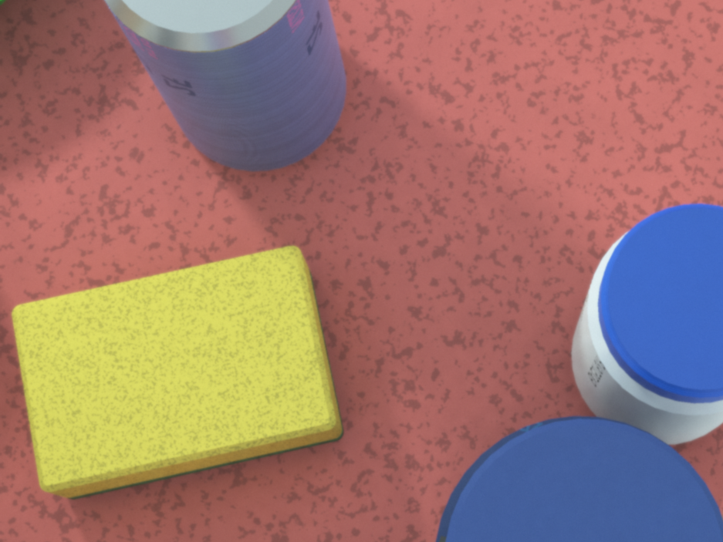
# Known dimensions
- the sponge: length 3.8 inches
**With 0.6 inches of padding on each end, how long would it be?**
Going by the figure you gave, it's 5 inches.

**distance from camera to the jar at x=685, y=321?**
The camera depth at the jar at x=685, y=321 is 15.4 inches.

